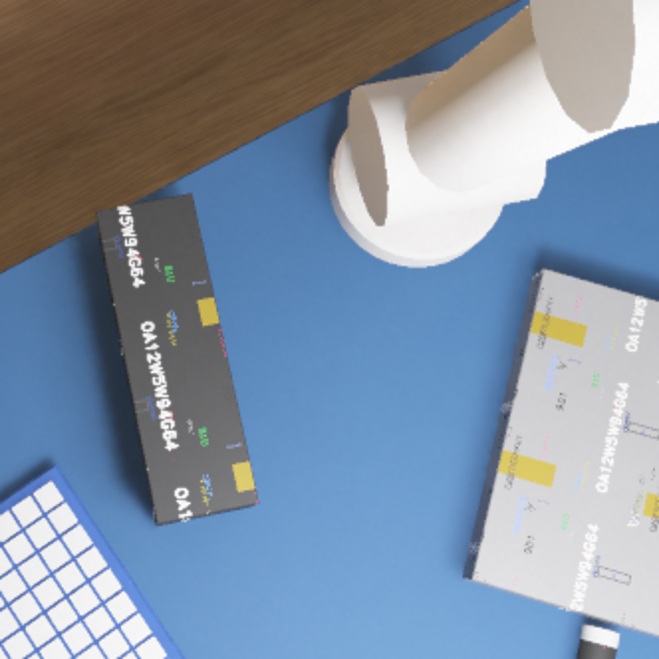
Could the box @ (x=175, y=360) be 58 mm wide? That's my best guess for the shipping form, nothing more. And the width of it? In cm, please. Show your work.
Depth ≈ 92.4 cm
Endpoints: (126, 368), (225, 349)
Span in pixels = √((225 − 126)² + (368 − 349)²) = 101 px
Focal length ≈ 1300 px
Actual span = depth × span in pixels / focal length = 92.4 × 101 / 1300 = 7.2 cm
